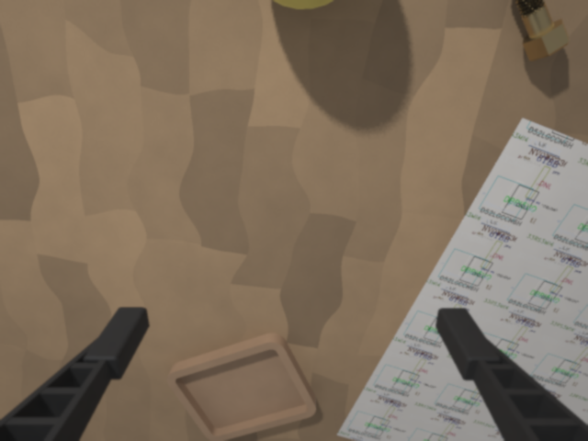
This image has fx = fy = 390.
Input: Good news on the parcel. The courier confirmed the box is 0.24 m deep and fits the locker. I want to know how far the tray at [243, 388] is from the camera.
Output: 0.327 m.
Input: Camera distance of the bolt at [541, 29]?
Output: 0.203 m.
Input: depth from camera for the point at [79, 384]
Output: 0.089 m.
